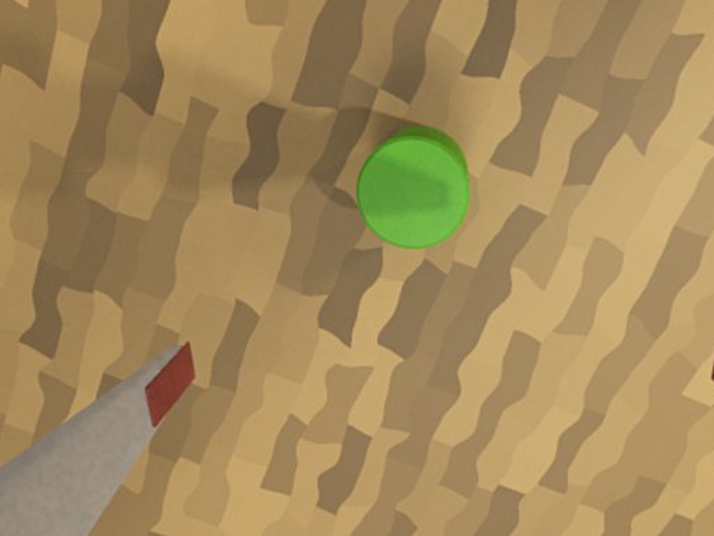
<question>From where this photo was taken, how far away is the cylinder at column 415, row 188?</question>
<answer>19.6 cm</answer>
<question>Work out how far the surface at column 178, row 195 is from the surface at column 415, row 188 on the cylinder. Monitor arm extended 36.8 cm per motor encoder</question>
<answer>11.7 cm</answer>
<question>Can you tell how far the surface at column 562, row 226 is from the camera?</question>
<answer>24 cm</answer>
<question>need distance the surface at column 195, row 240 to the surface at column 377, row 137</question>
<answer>9.3 cm</answer>
